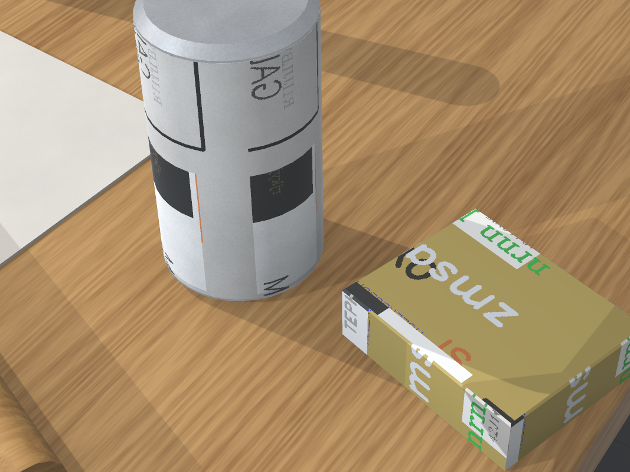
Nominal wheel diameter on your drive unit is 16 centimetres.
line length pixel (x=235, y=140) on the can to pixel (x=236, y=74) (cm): 3
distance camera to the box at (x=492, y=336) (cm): 47
